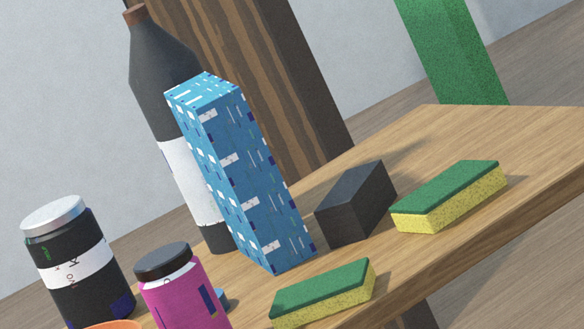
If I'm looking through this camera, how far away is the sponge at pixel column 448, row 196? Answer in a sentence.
The sponge at pixel column 448, row 196 has a depth from the camera of 259 cm.
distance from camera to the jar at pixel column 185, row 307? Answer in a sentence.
Along the camera's viewing axis, the jar at pixel column 185, row 307 is 247 cm out.
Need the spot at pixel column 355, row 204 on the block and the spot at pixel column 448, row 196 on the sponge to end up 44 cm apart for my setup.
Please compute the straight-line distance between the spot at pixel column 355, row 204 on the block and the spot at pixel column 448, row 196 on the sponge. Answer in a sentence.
The direct distance between the spot at pixel column 355, row 204 on the block and the spot at pixel column 448, row 196 on the sponge works out to 13 cm.
